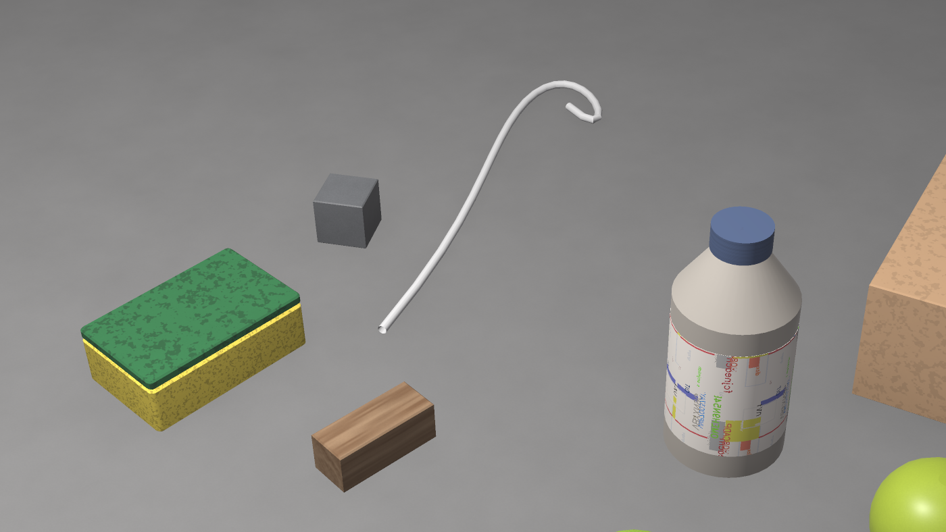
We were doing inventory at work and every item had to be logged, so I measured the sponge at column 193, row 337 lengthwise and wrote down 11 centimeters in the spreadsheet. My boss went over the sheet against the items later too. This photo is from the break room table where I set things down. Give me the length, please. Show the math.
Physical size ~ 11.0 cm (as stated)
There's nothing to calculate: the length is 11.0 cm.
